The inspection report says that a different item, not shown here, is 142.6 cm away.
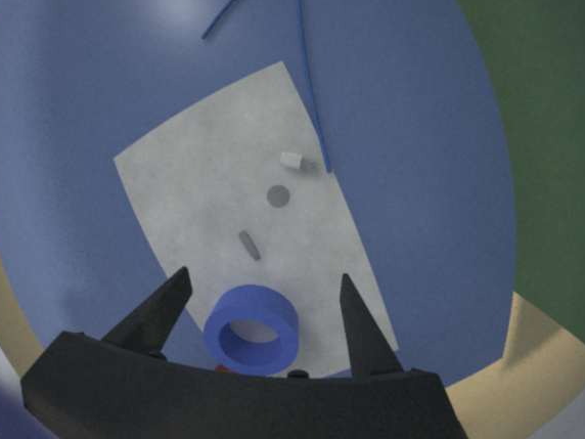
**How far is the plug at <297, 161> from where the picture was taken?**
25.9 cm

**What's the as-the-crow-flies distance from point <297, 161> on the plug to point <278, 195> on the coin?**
4.4 cm

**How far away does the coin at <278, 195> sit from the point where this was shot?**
27.9 cm

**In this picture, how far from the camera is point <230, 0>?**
22.2 cm

